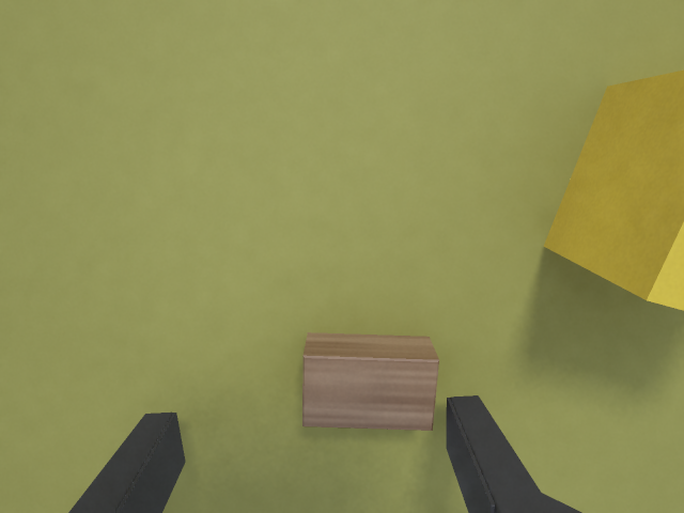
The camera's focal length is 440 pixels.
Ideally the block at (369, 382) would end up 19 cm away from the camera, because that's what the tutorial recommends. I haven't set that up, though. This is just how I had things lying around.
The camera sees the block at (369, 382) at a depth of 10.3 cm.
